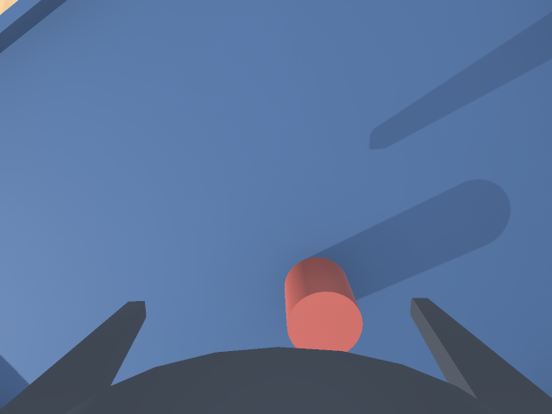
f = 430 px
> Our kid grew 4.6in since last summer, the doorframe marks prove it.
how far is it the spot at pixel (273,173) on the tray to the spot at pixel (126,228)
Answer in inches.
2.6in
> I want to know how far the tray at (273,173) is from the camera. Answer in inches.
6.8in
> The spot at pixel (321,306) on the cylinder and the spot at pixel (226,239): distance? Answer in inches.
2in
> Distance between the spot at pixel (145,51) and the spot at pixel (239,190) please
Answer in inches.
2.5in
